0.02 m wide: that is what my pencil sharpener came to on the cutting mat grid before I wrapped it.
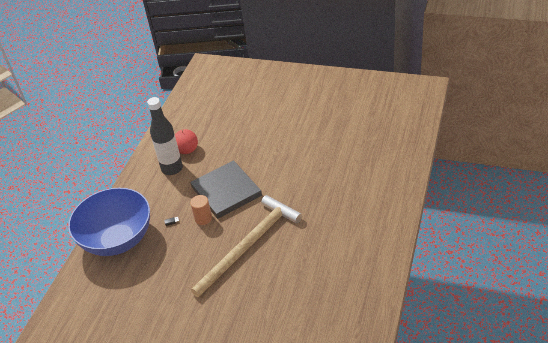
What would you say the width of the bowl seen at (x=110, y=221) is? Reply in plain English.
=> It's about 0.2 m across.
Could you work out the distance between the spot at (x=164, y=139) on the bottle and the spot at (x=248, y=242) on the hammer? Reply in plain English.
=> Approximately 0.36 m.
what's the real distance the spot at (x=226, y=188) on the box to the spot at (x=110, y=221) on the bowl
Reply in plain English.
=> ~0.31 m
